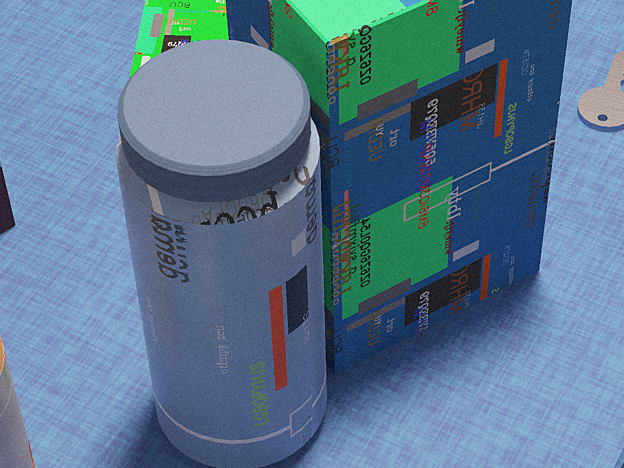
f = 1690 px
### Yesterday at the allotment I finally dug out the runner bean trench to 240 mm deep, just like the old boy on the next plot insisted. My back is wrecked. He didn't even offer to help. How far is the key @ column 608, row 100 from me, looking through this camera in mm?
approx. 694 mm

